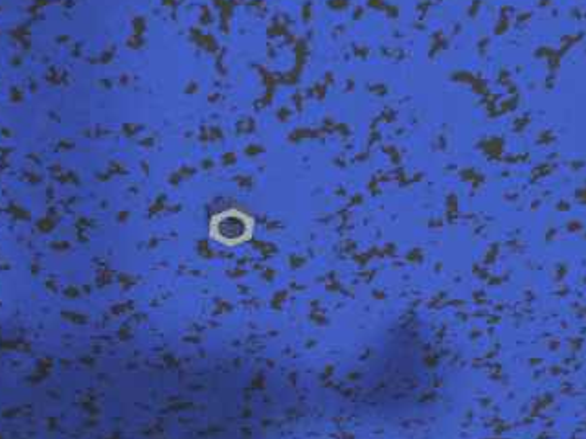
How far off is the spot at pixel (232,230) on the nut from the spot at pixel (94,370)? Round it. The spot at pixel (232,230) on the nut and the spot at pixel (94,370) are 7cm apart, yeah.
7cm
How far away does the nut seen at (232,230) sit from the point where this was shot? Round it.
18cm
